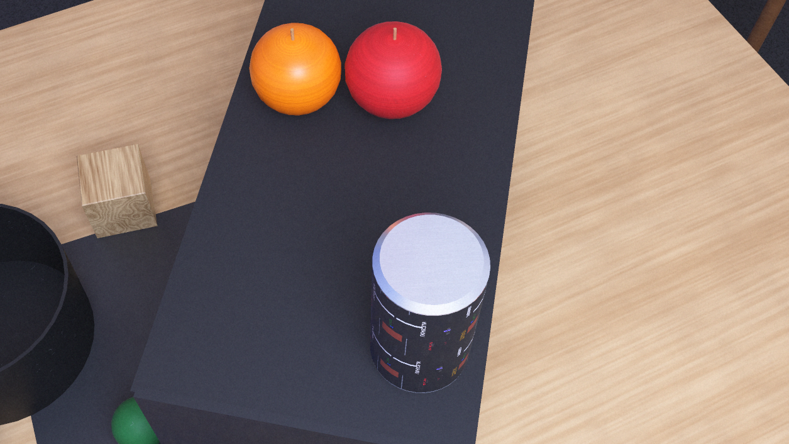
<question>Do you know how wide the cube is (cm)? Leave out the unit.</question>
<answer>6.3</answer>
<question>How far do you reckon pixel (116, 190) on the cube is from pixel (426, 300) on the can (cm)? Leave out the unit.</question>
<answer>43.1</answer>
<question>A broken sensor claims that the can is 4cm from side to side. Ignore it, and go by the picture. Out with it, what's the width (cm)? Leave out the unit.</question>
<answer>6.3</answer>
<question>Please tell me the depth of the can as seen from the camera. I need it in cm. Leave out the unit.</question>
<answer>48.6</answer>
